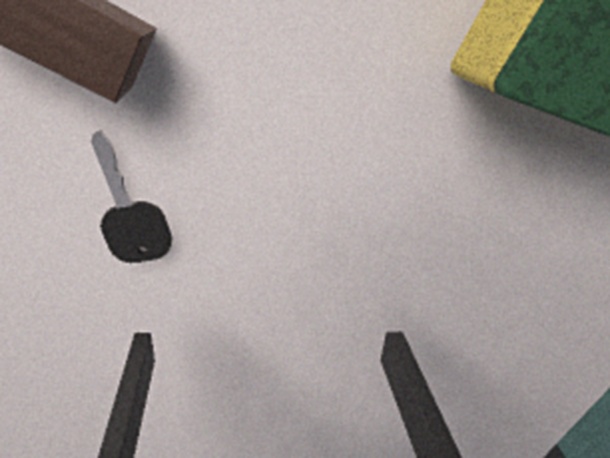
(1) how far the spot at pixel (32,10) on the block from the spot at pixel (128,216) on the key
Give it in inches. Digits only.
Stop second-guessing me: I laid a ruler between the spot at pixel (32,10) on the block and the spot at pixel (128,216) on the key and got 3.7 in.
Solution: 3.7
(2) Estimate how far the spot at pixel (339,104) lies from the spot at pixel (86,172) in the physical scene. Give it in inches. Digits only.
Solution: 4.6
